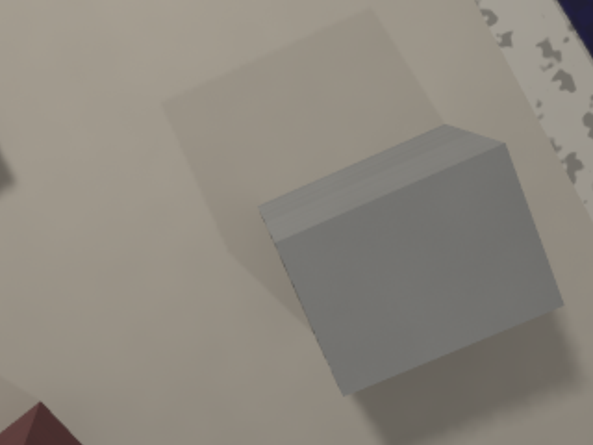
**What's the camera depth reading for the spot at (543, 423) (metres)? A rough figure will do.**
0.27 m

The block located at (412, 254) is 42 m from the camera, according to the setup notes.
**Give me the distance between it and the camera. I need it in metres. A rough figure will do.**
That 42 m doesn't fit this picture. I'd estimate 0.2 m.

